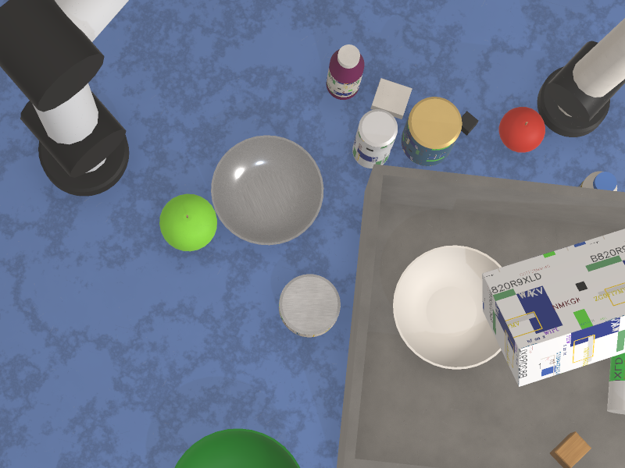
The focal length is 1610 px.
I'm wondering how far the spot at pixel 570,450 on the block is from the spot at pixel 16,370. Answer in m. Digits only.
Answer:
0.77
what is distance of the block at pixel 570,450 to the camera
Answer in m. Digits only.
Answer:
2.19
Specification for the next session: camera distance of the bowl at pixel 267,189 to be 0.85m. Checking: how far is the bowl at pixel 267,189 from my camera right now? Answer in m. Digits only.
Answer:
2.28
